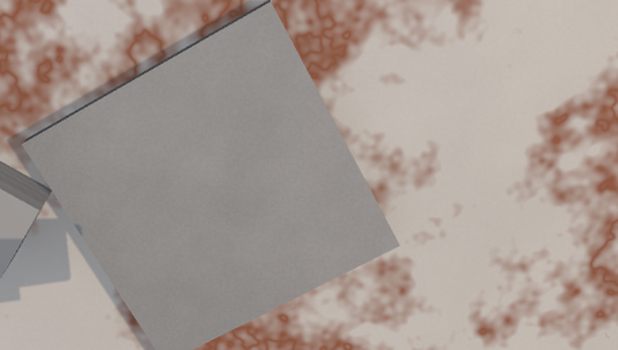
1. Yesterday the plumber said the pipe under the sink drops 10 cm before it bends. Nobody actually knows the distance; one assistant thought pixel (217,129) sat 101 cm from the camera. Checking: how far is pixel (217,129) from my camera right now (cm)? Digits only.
22.6
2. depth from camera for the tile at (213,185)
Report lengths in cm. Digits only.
23.1
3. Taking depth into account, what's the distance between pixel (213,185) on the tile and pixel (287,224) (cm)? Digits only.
2.3
